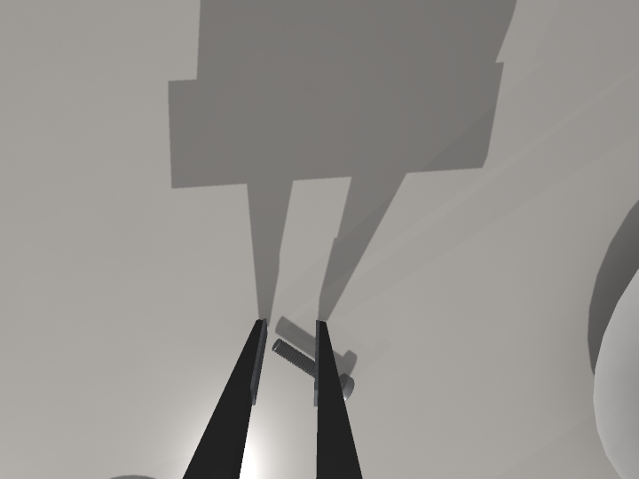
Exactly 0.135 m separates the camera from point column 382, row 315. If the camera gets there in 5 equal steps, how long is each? 0.027 m
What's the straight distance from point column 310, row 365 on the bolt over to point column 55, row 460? 0.097 m
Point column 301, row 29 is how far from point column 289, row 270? 0.073 m
